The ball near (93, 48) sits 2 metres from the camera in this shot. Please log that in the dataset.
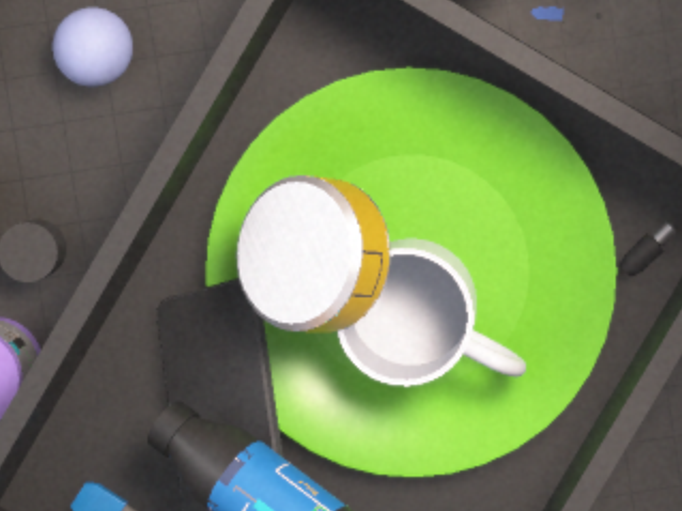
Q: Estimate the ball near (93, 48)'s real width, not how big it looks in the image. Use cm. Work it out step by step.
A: Distance = 200.0 cm (from the question)
Edge pixels: (54, 47), (131, 47)
Apparent size = 131 - 54 = 77 px
Focal length ~ 3060 px
Real size = distance * apparent size / focal length = 200.0 * 77 / 3060 = 5.0 cm
